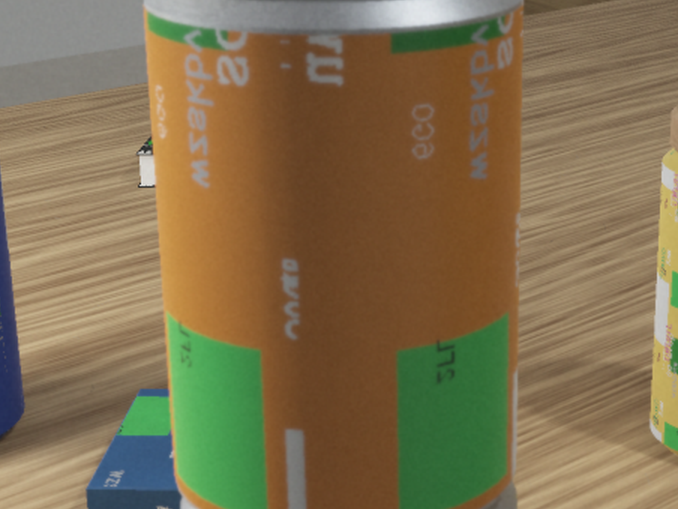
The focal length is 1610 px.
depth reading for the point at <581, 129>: 43.2 inches
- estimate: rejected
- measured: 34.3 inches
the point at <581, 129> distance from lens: 34.3 inches
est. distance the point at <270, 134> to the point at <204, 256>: 0.9 inches
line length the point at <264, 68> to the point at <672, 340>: 10.5 inches
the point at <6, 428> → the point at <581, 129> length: 17.8 inches
